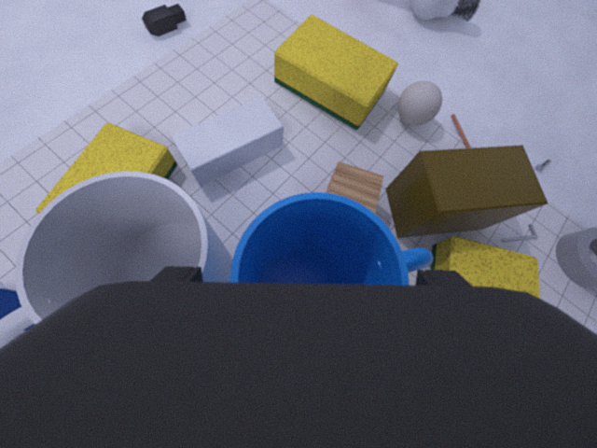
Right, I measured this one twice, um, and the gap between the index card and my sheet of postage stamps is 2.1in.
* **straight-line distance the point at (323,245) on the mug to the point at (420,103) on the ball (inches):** 6.6
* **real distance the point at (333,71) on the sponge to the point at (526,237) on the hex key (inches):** 9.2
